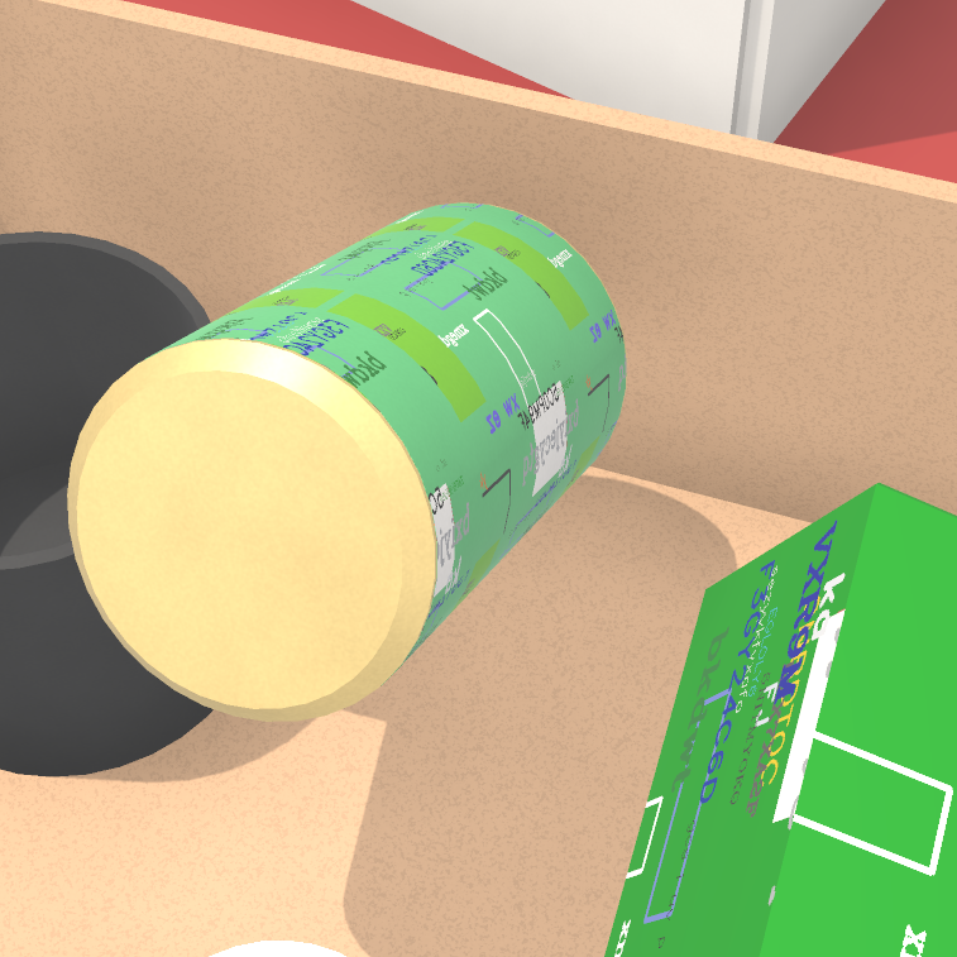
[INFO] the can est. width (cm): 6
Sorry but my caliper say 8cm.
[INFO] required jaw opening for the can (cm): 8
